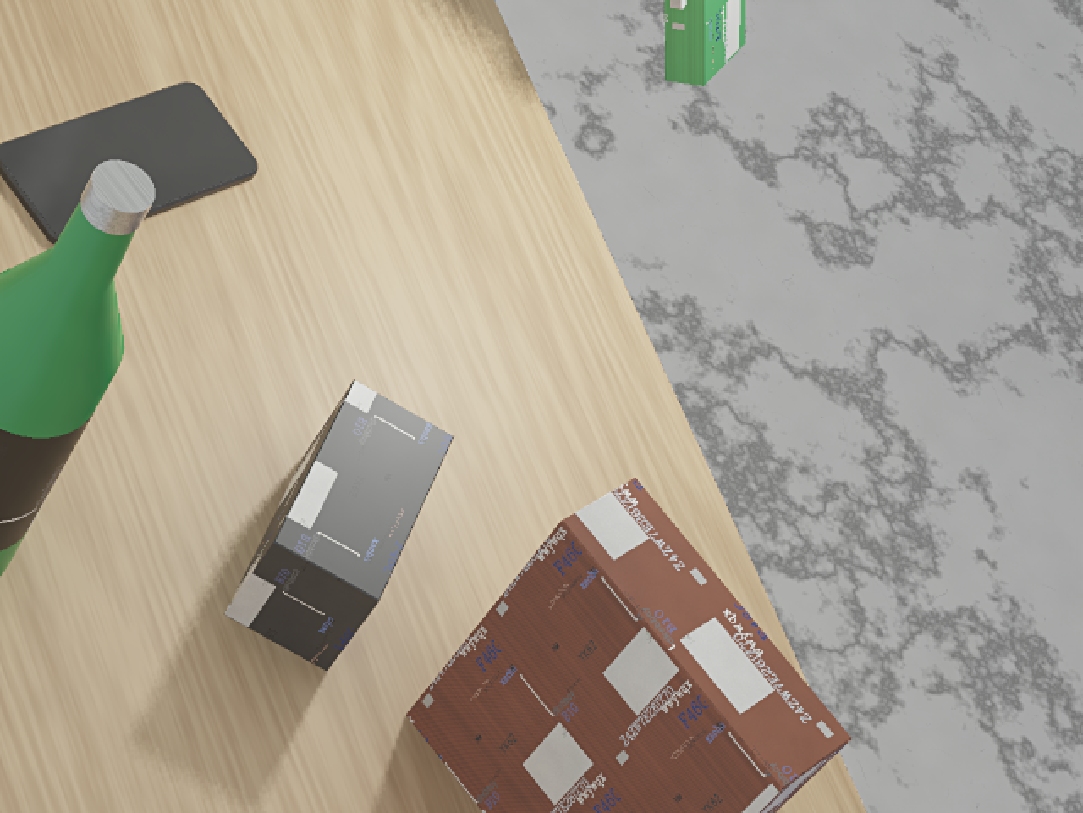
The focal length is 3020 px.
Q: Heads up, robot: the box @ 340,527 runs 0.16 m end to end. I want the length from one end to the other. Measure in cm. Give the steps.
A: Real size = 16.0 cm (as stated)
Answer: 16.0 cm
